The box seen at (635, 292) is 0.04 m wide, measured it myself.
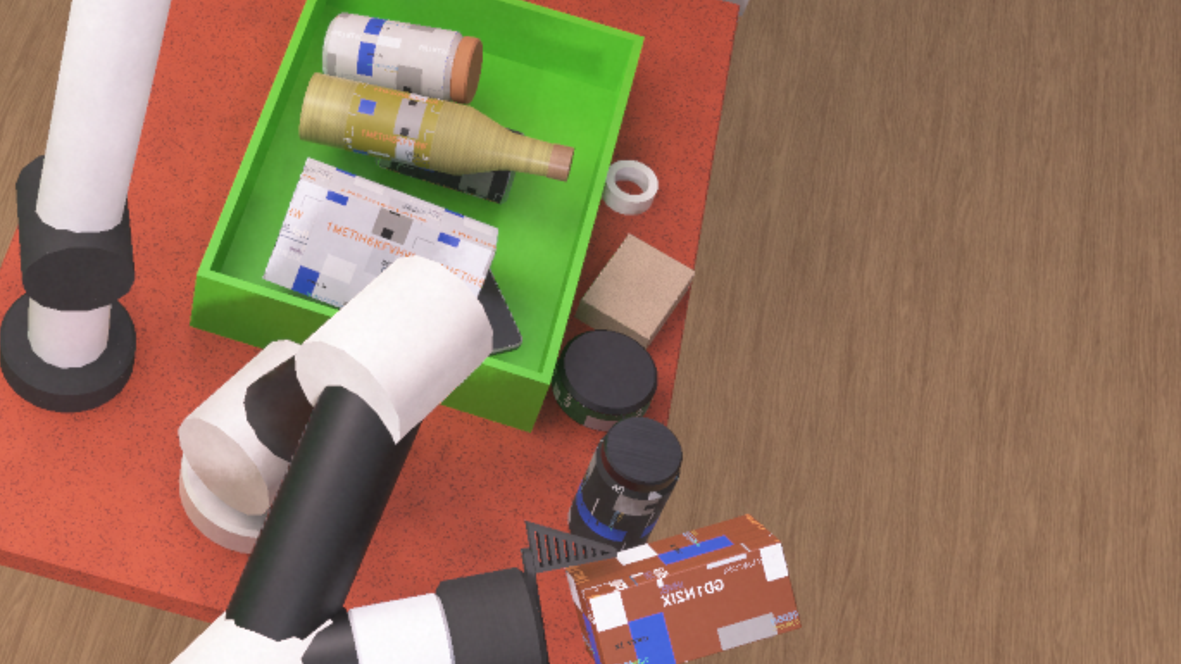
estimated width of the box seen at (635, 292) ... 0.04 m
